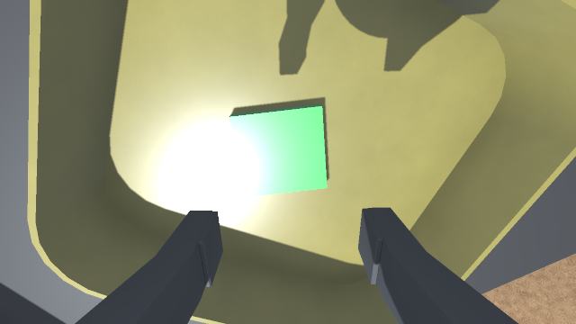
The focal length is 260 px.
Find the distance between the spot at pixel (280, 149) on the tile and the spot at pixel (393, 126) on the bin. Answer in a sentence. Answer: The distance from the spot at pixel (280, 149) on the tile to the spot at pixel (393, 126) on the bin is 9.3 cm.
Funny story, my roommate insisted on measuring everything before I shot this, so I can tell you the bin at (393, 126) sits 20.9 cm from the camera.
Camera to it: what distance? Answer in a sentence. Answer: The camera is separated from the bin at (393, 126) by 20.9 cm.
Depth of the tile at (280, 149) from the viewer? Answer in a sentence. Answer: The camera is separated from the tile at (280, 149) by 20.4 cm.
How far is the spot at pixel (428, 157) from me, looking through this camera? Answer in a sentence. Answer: The spot at pixel (428, 157) is at a depth of 22.1 cm.
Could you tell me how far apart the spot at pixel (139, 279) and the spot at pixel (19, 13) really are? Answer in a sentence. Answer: Measured in 3D, the distance from the spot at pixel (139, 279) to the spot at pixel (19, 13) is 21.6 cm.
